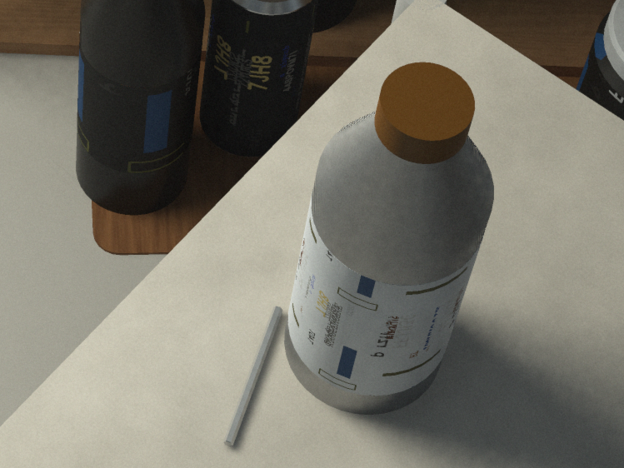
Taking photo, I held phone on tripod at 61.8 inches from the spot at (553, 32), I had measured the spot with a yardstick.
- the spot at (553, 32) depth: 61.8 inches.
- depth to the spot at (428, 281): 35.9 inches.
